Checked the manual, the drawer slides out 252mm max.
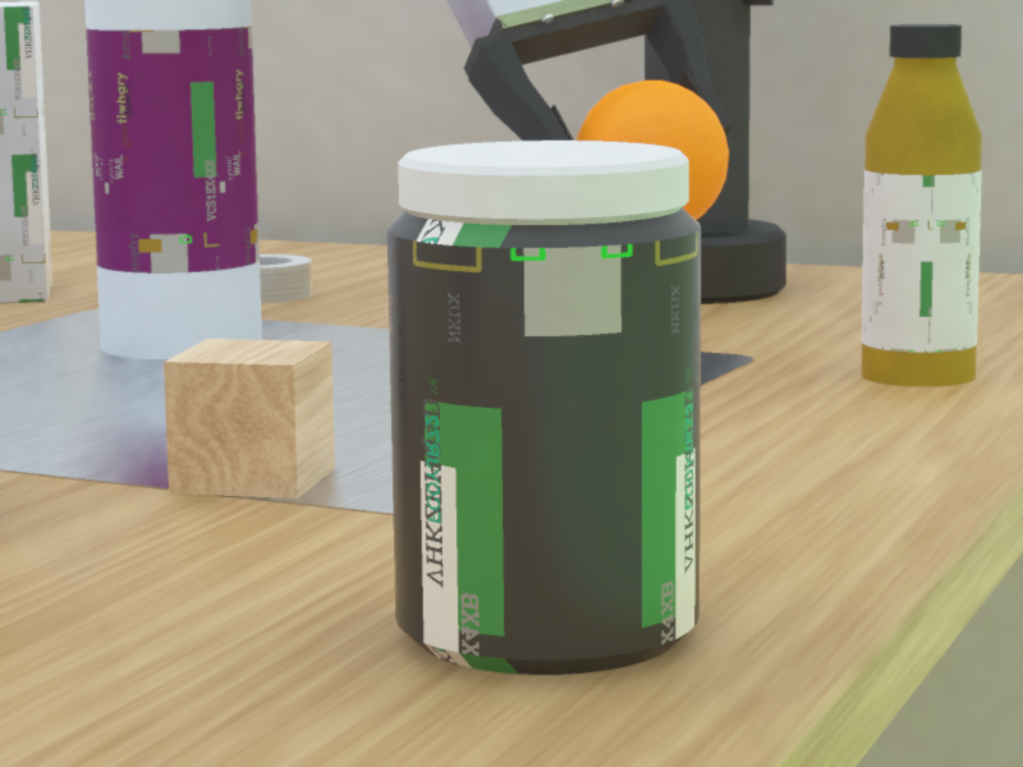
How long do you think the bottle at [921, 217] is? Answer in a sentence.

I'd say 152mm.

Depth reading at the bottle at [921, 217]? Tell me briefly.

986mm, roughly.

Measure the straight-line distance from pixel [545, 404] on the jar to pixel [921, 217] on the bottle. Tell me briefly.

Roughly 426mm.

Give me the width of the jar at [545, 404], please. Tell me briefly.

roughly 83mm

